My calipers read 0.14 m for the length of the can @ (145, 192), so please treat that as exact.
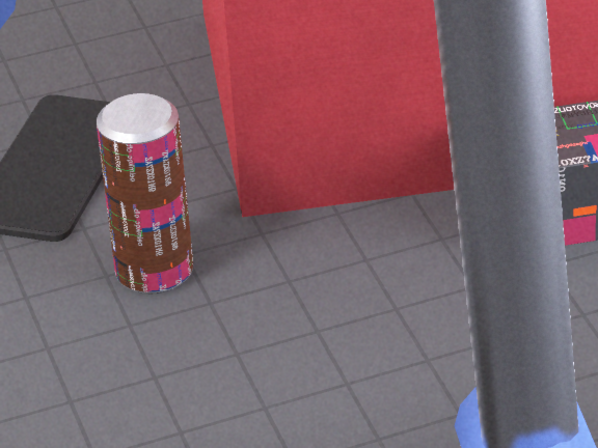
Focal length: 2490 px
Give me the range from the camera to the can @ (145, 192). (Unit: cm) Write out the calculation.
True size = 14.0 cm (as stated)
Endpoints: (134, 95), (159, 292)
Size in pixels = √((159 - 134)² + (292 - 95)²) = 199 px
Depth = focal length · true size / size in pixels = 2490 · 14.0 / 199 = 175.2 cm
